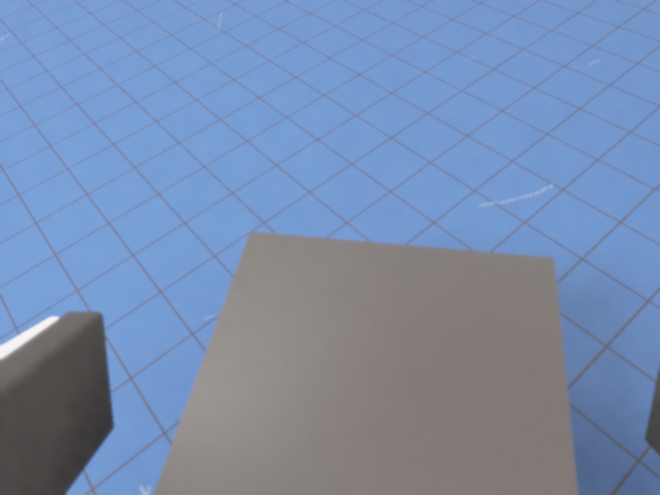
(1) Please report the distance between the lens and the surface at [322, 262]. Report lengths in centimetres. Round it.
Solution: 9 cm
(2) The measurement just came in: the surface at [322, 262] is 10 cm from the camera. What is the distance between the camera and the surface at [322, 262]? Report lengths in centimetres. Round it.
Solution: 10 cm
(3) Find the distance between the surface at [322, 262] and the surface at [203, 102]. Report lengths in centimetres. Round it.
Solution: 16 cm
